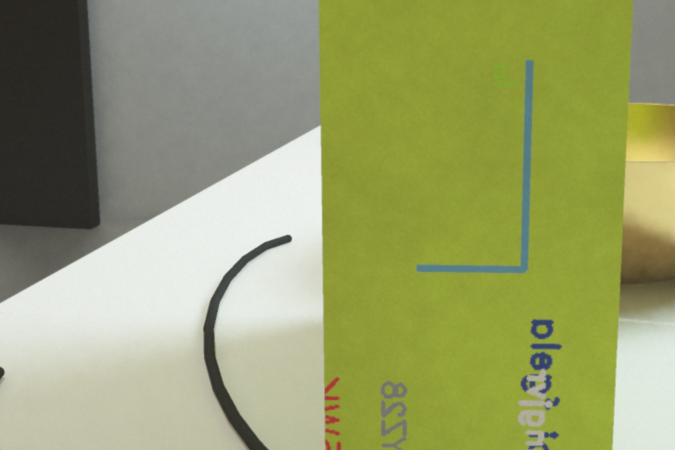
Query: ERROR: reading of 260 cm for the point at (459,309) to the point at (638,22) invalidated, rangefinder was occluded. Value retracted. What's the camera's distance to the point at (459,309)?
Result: Around 24.8 cm.
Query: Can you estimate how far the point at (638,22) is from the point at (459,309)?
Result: Around 357.2 cm.
